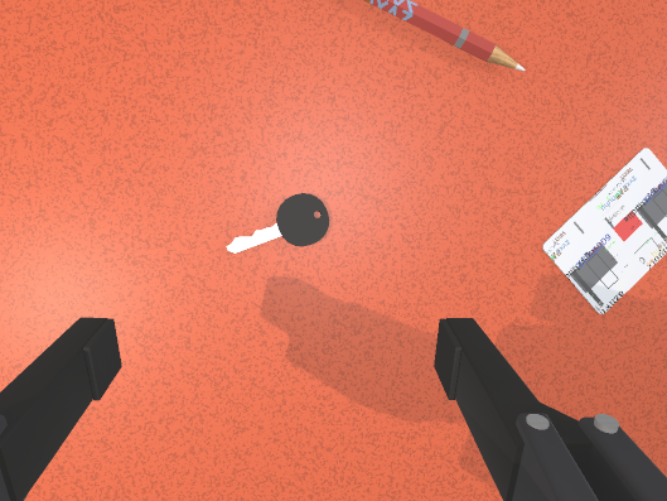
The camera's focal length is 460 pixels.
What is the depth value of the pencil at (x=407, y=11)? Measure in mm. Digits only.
250
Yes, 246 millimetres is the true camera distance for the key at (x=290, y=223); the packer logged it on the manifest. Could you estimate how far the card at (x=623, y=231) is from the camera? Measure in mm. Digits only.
274
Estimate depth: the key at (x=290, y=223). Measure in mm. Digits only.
246
